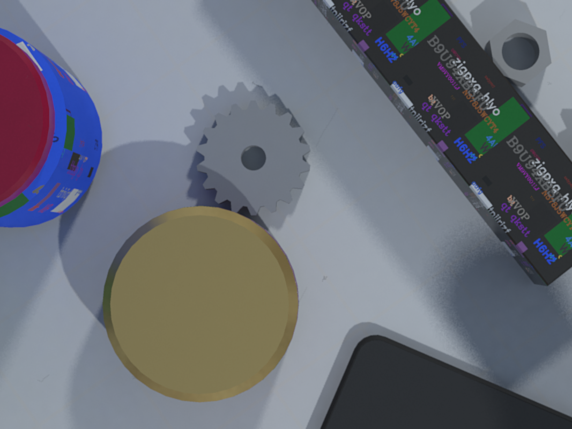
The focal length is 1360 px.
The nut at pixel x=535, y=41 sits 61.1 centimeters from the camera.
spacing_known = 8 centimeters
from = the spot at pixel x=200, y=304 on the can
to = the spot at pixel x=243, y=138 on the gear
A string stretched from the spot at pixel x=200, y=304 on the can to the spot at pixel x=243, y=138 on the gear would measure 8 centimeters.
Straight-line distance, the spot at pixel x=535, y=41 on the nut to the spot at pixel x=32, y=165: 23.8 centimeters.
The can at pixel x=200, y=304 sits 58.8 centimeters from the camera.
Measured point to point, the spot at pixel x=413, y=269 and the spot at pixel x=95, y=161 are 15.2 centimeters apart.
